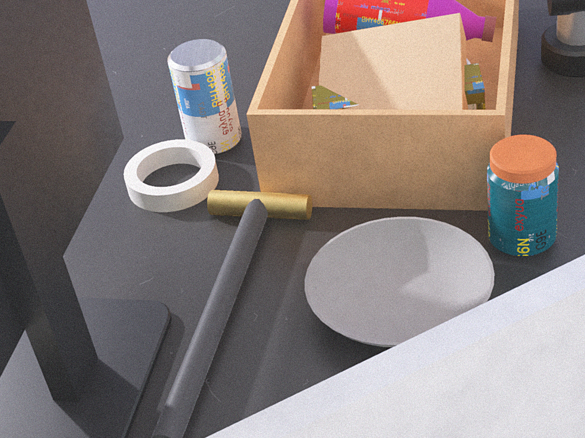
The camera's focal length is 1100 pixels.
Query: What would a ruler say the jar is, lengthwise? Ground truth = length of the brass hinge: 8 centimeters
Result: Estimated 12 centimeters.
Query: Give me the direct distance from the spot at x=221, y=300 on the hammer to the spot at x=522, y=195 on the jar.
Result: Approximately 30 centimeters.
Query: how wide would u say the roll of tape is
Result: Around 10 centimeters across.
